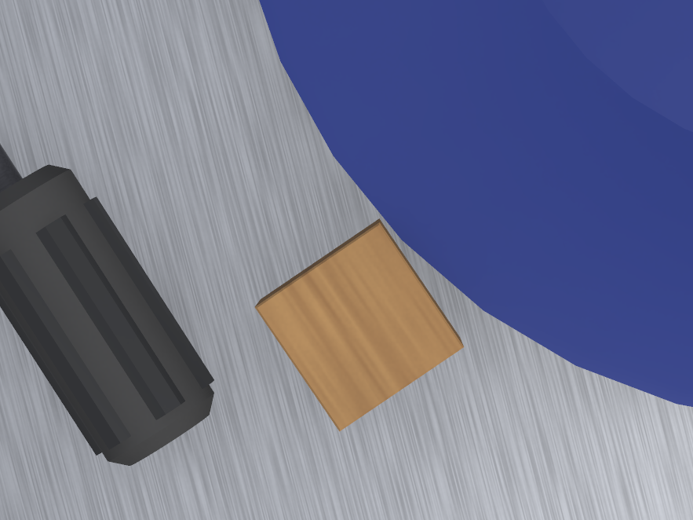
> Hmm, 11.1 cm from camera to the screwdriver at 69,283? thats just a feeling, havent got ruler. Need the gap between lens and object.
The screwdriver at 69,283 is at a depth of 55.3 cm.
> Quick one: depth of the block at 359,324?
Seen from the camera, the block at 359,324 lies at a depth of 55 cm.
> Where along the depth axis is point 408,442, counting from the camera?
The camera sees point 408,442 at a depth of 57.9 cm.
